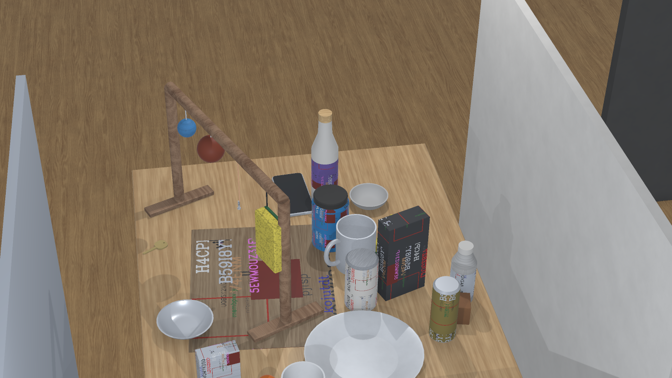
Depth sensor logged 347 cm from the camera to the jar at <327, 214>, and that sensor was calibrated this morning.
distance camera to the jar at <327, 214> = 347 cm
